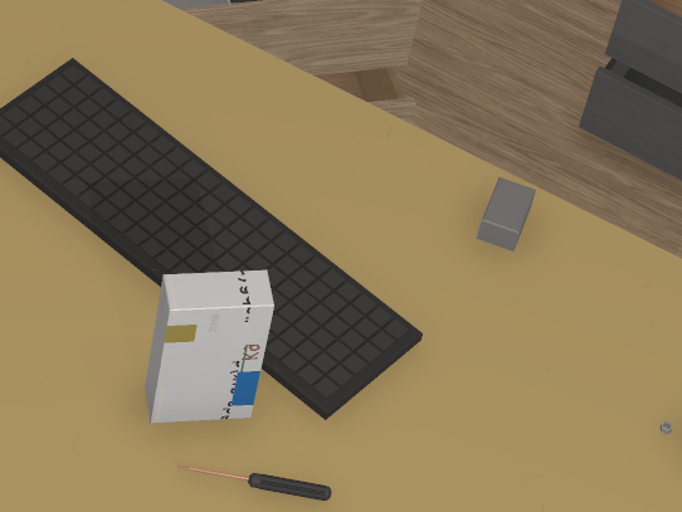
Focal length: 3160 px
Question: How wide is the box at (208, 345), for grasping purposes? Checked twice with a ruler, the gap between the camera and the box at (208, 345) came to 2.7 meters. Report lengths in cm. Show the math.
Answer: Distance from the camera = 270.0 cm (your figure)
Opposite edges: (152, 337), (263, 355)
Size in pixels = √((263 − 152)² + (355 − 337)²) = 112 px
Actual size = distance from the camera × size in pixels ÷ focal length = 270.0 × 112 ÷ 3160 = 9.6 cm
